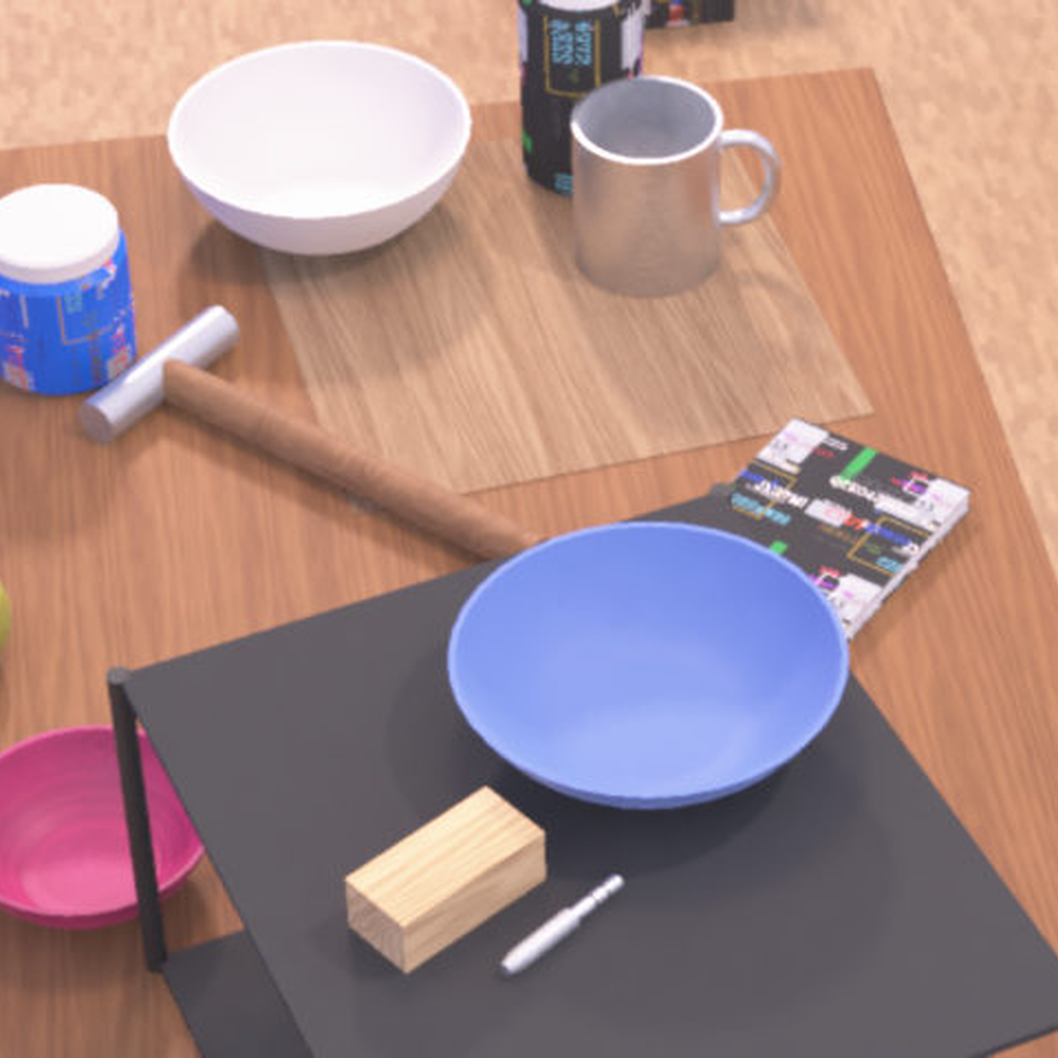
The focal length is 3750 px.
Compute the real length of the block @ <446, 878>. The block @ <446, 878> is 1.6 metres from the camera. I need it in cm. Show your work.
Depth ≈ 160.0 cm (your figure)
Edges: (361, 935), (530, 822)
Size in the image = √((530 − 361)² + (935 − 822)²) = 203 px
Actual size = depth × size in the image / focal length = 160.0 × 203 / 3750 = 8.7 cm
